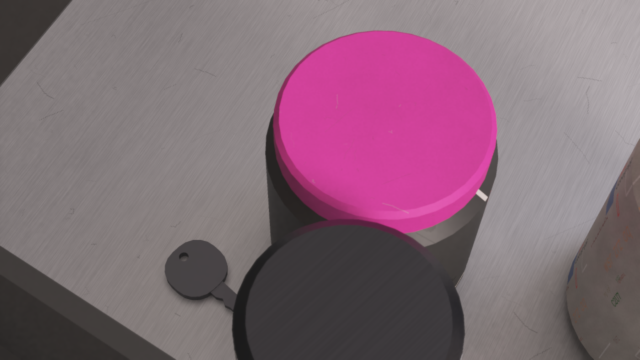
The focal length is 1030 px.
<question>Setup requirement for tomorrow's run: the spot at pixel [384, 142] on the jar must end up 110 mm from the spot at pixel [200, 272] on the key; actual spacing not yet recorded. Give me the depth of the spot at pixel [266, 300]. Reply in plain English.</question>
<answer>The camera depth at the spot at pixel [266, 300] is 292 mm.</answer>
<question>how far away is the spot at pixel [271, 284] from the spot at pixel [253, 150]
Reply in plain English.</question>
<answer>From the spot at pixel [253, 150] to the spot at pixel [271, 284] it is 169 mm.</answer>
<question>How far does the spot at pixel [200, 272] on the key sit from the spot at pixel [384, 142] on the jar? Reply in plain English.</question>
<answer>The segment joining the spot at pixel [384, 142] on the jar and the spot at pixel [200, 272] on the key has a length of 117 mm.</answer>
